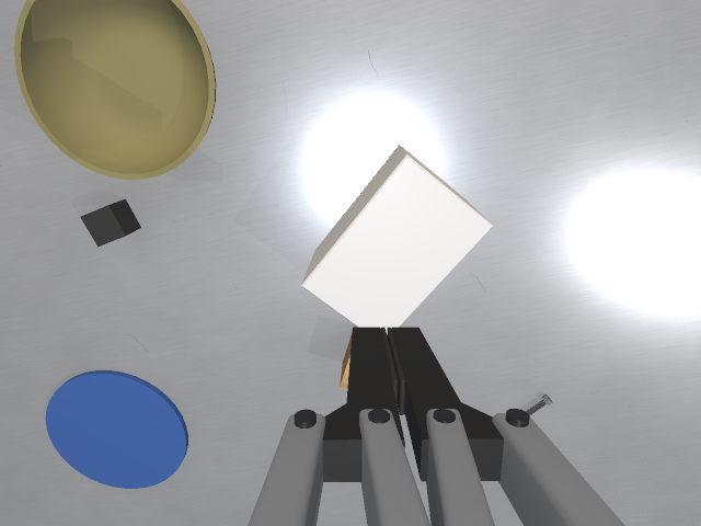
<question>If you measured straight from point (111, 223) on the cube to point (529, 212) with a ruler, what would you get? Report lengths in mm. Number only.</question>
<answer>238</answer>
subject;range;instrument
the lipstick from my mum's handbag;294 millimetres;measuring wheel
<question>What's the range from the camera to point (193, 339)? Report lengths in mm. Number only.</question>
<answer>289</answer>
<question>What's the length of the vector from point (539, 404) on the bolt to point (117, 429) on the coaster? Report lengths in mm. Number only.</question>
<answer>295</answer>
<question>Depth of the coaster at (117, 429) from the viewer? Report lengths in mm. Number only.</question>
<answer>313</answer>
